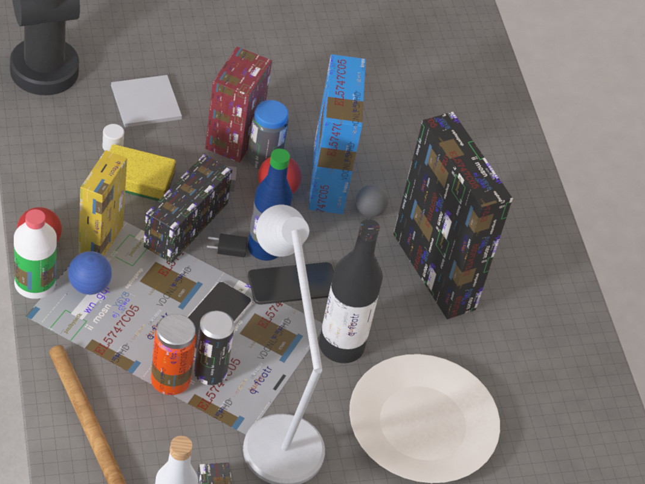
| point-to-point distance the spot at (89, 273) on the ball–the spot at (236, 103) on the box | 0.4 m |
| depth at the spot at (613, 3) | 4.64 m |
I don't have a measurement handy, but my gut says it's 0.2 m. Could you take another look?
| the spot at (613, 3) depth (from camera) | 4.64 m |
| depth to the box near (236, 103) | 2.89 m |
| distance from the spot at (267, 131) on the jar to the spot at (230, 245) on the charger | 0.21 m |
